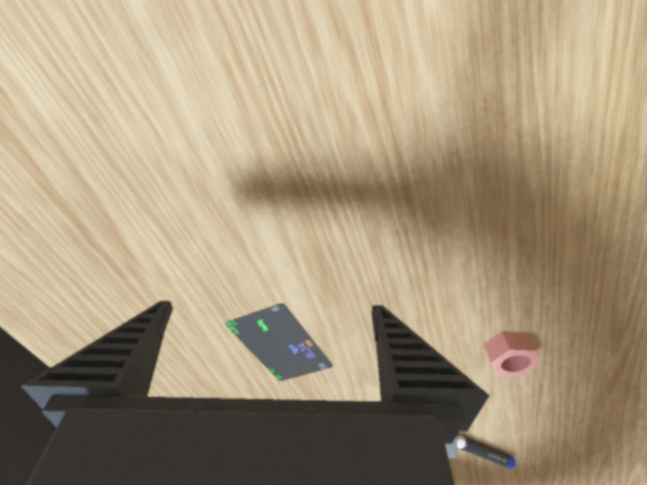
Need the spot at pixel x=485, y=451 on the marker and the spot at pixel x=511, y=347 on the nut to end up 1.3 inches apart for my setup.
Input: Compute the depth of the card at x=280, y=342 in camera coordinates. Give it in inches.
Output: Approximately 12 inches.
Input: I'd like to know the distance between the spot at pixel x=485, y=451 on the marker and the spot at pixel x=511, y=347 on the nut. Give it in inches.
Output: Approximately 6.8 inches.
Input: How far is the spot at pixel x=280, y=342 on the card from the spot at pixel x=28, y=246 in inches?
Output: Approximately 7.5 inches.
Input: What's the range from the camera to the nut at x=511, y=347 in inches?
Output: Approximately 11 inches.
